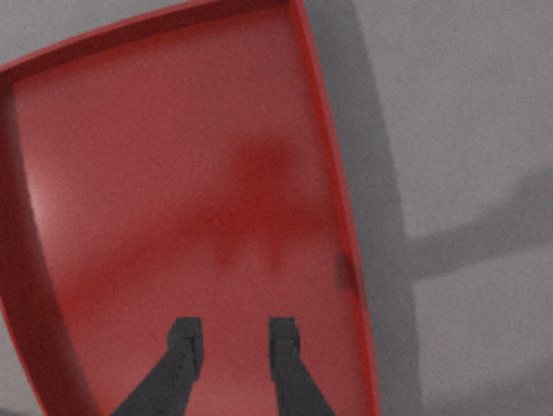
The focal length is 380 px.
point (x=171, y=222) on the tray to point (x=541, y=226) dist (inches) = 7.8
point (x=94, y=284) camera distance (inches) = 6.7
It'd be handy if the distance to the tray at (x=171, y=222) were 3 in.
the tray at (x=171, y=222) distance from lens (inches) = 6.6
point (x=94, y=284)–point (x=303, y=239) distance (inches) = 4.1
